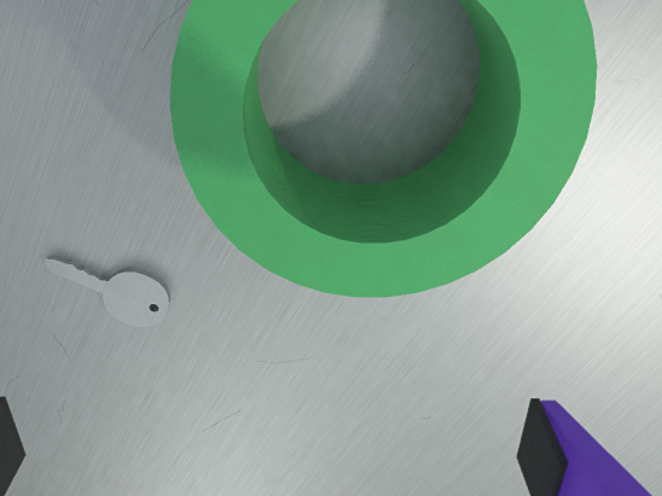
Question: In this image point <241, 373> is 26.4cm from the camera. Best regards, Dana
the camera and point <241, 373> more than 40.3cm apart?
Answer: nope

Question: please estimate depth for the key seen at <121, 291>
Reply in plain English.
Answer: The camera is 23.9cm from the key seen at <121, 291>.

